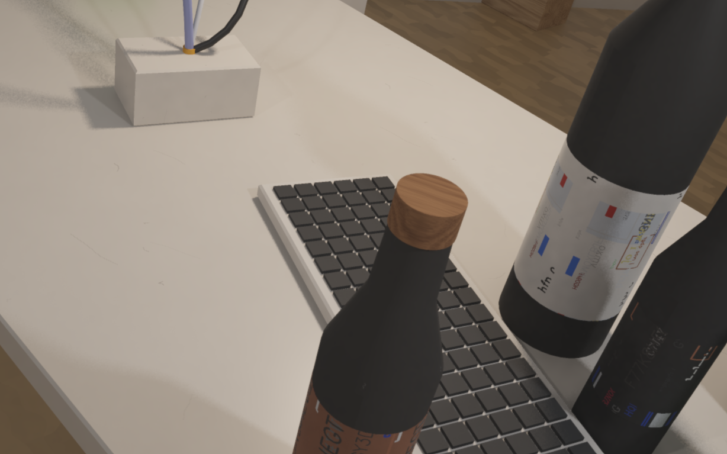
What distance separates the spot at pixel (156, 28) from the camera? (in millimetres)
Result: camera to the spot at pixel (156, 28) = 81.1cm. 811 mm
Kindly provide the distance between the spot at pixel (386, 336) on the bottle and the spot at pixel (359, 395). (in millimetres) approximately 28 mm
